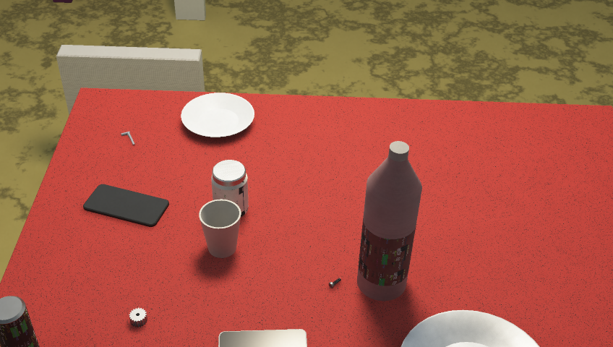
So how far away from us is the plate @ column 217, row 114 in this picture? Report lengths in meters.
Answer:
about 1.75 metres
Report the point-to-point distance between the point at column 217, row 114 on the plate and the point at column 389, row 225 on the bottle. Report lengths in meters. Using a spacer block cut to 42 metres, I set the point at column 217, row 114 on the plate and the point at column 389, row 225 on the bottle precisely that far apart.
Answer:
Roughly 0.64 metres. The 42 metres figure must have the wrong number or unit.
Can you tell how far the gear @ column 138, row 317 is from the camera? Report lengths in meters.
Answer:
about 1.31 metres
